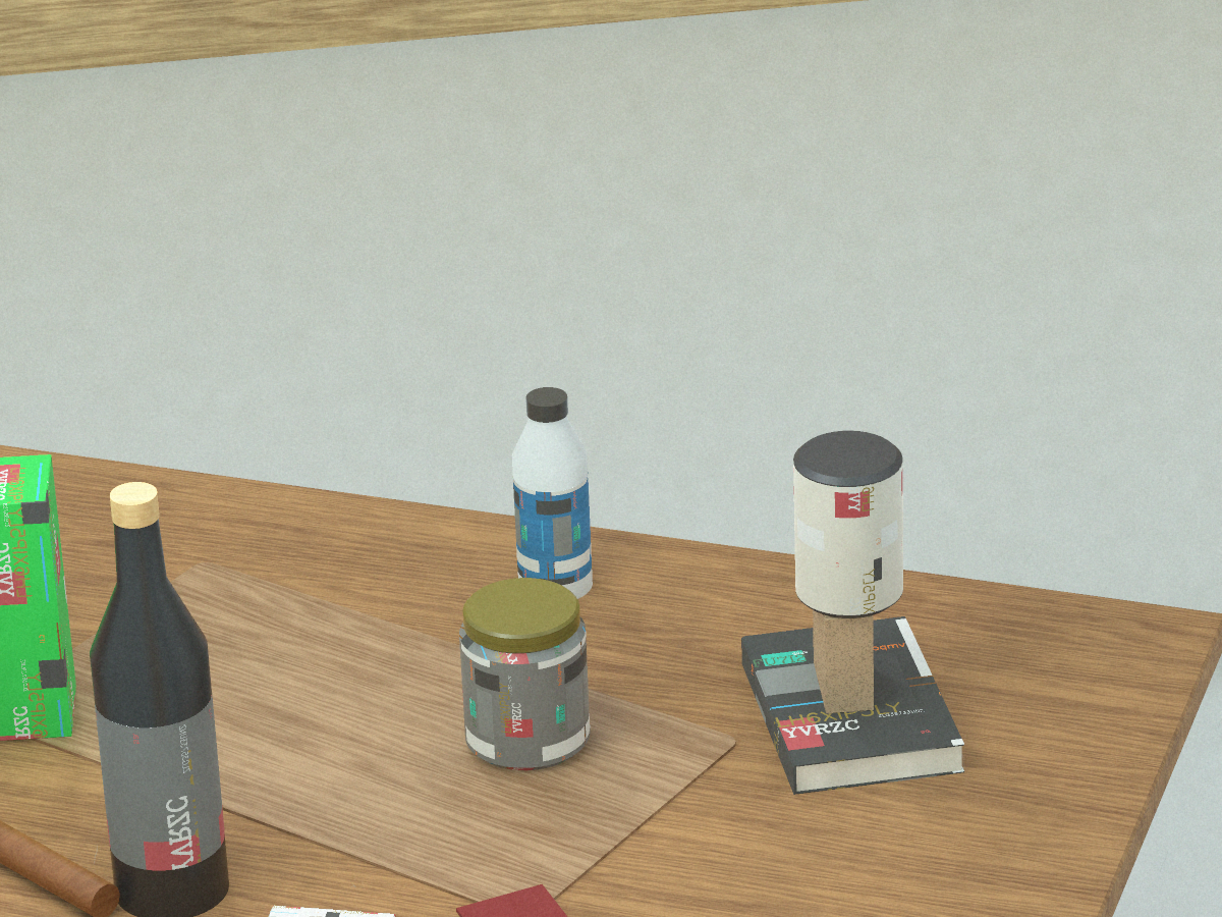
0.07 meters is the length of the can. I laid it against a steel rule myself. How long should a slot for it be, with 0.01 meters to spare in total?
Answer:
0.08 meters
